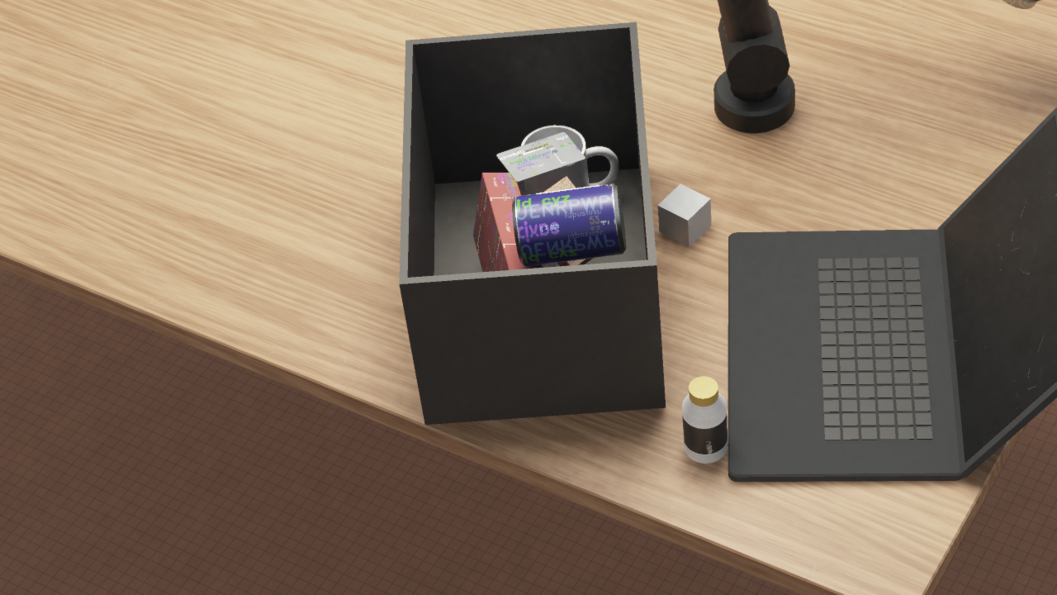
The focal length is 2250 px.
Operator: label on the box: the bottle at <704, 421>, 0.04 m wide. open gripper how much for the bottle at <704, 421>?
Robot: 0.04 m
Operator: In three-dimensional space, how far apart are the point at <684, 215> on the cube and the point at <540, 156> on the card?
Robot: 0.16 m
